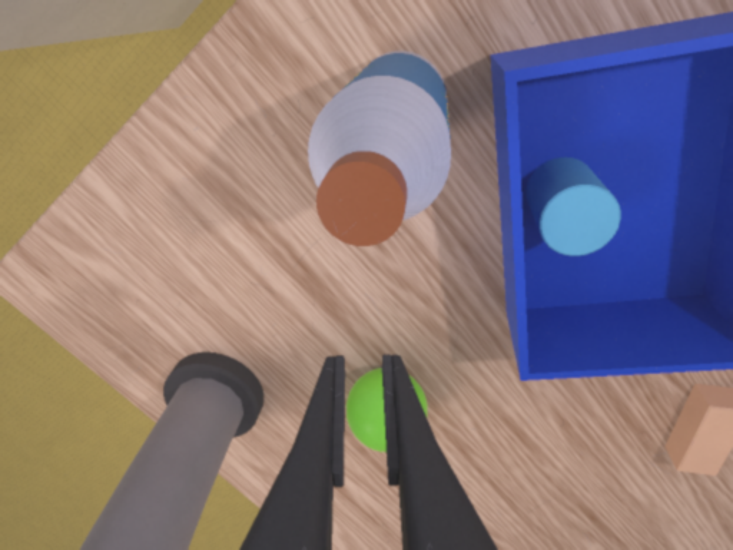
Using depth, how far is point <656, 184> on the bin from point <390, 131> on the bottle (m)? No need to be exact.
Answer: 0.23 m
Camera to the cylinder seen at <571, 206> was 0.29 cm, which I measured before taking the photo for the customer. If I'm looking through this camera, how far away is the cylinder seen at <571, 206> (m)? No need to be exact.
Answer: That 0.29 cm doesn't fit this picture. I'd estimate 0.29 m.
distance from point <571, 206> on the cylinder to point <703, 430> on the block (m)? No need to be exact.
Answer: 0.24 m
